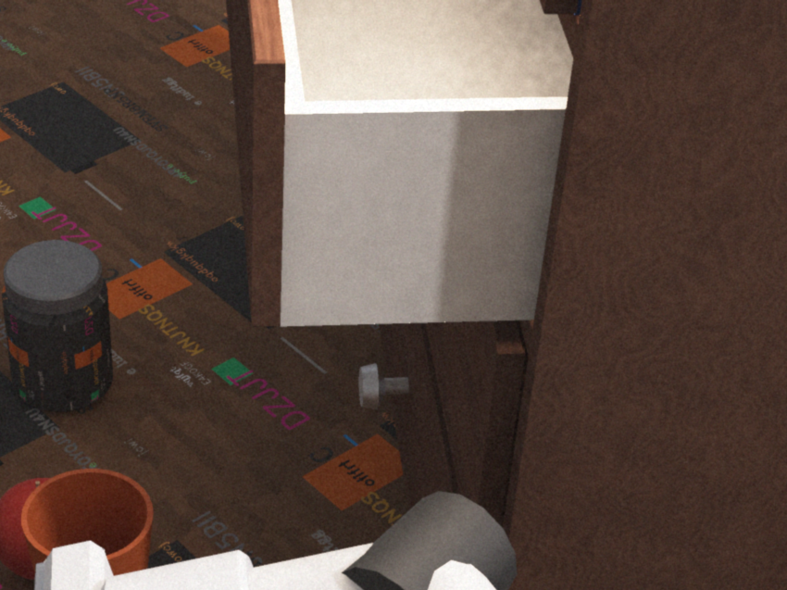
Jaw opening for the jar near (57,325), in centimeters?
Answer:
roughly 6.5 centimeters
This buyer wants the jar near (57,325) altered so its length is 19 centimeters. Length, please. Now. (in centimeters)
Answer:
Around 10.9 centimeters, longest side.
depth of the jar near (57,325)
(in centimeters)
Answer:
Looks like 106.5 centimeters.
